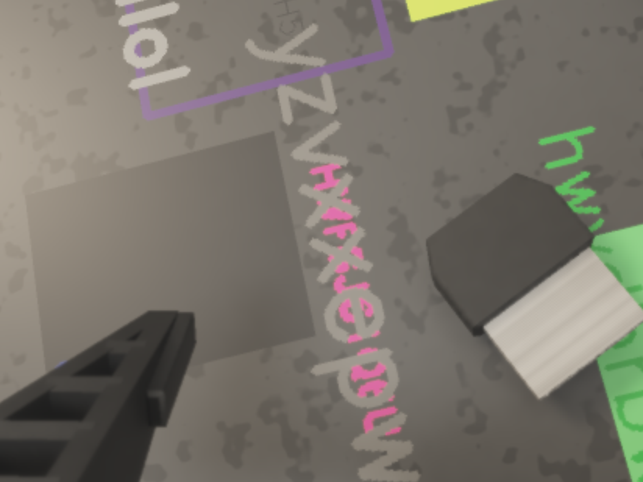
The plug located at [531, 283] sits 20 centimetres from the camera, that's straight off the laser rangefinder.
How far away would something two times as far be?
40 centimetres
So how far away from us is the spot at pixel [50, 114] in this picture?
24.8 centimetres
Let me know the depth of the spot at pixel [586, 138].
22 centimetres
